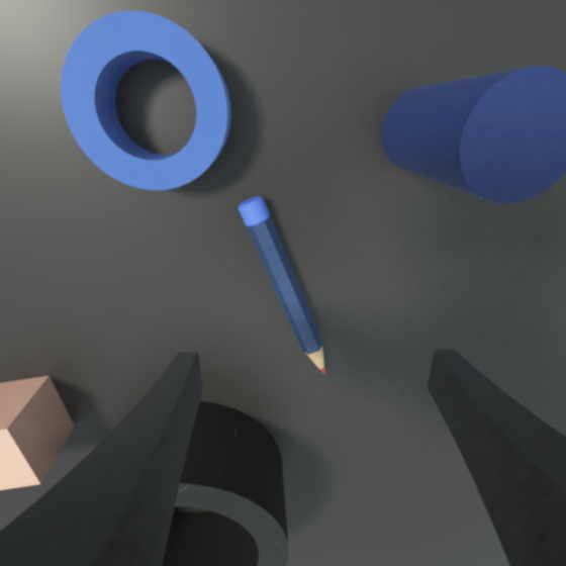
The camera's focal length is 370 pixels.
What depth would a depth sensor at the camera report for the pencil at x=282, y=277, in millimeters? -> Roughly 156 millimeters from the viewpoint.
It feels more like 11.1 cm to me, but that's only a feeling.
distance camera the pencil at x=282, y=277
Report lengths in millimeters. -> I'd say 156 millimeters.
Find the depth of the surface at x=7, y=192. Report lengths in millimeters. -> The camera is 144 millimeters from the surface at x=7, y=192.
